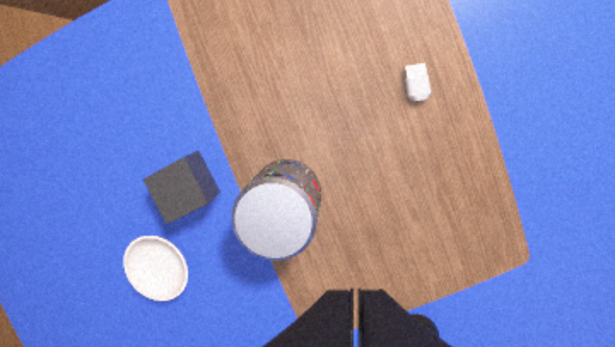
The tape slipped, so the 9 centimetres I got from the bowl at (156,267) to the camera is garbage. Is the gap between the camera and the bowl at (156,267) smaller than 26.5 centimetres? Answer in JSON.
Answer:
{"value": false}
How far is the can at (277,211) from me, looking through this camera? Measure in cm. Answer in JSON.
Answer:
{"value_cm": 38}
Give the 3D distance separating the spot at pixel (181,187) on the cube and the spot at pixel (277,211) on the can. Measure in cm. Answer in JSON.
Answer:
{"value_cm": 12}
